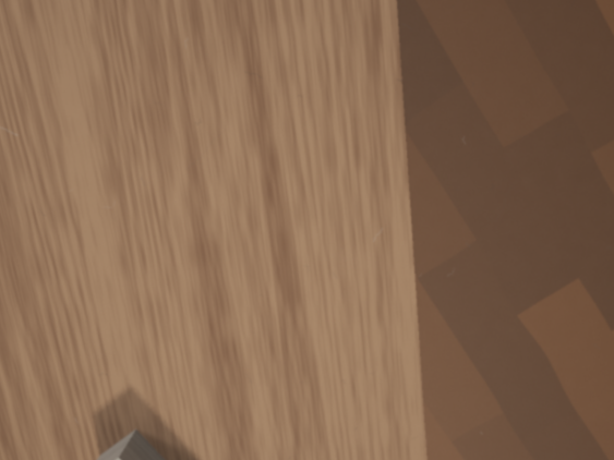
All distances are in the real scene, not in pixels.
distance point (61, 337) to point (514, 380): 248 mm
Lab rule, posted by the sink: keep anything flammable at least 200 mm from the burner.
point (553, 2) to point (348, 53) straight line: 96 mm
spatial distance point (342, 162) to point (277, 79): 51 mm
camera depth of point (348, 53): 242 mm
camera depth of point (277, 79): 246 mm
